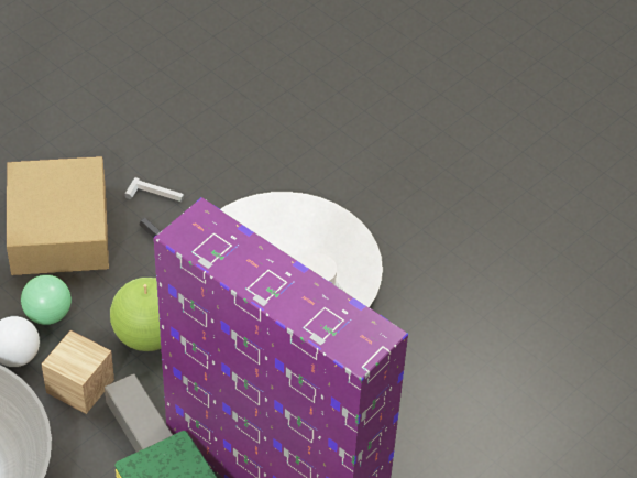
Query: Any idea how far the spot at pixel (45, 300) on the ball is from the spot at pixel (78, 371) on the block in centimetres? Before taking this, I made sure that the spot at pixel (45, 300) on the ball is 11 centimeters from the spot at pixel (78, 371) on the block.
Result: 11 centimeters.
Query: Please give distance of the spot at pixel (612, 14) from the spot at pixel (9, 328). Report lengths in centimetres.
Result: 95 centimeters.
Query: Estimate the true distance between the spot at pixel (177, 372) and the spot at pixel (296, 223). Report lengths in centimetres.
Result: 36 centimeters.
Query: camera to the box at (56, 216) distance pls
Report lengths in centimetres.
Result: 195 centimeters.
